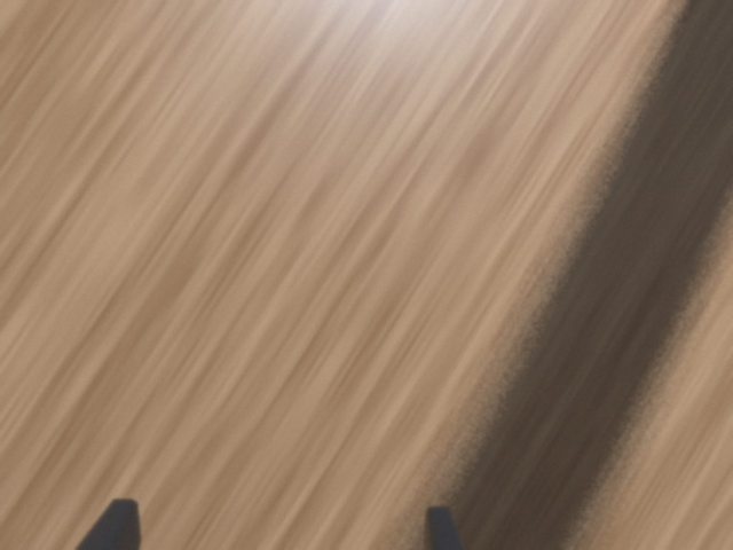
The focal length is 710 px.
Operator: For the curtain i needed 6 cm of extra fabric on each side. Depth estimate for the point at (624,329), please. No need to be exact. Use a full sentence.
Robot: Relative to the camera, the point at (624,329) sits at a depth of 27 cm.
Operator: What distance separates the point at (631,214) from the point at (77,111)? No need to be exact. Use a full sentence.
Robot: The vector from the point at (631,214) to the point at (77,111) has a length of 20 cm.
